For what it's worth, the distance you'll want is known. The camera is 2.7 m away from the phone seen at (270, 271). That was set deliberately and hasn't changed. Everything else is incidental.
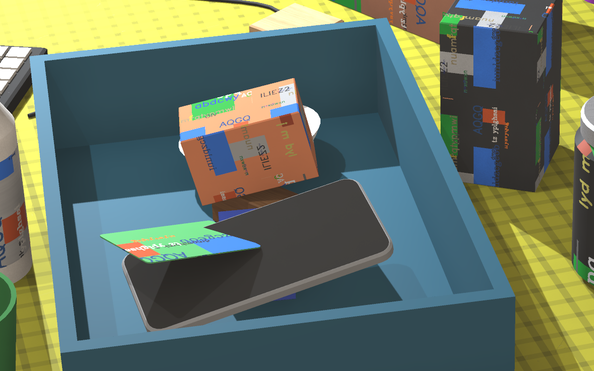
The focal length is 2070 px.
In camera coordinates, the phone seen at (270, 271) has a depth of 2.7 m.
